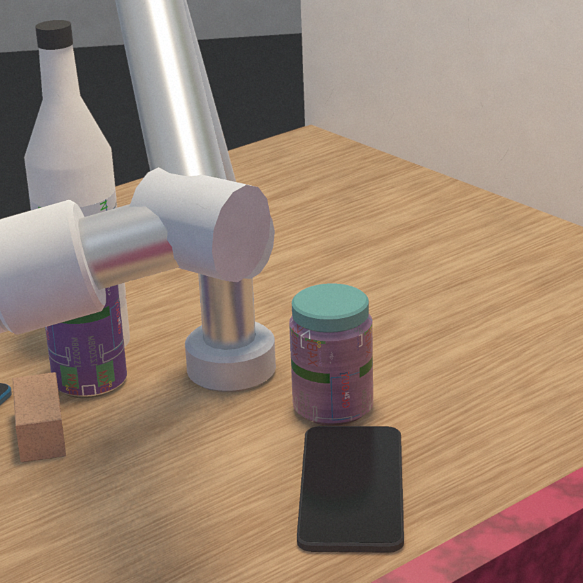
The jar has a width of 6.6 centimetres.
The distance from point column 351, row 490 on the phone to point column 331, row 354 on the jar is 11.8 centimetres.
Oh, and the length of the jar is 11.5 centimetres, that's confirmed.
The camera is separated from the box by 113.7 centimetres.
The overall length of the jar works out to 11.5 centimetres.
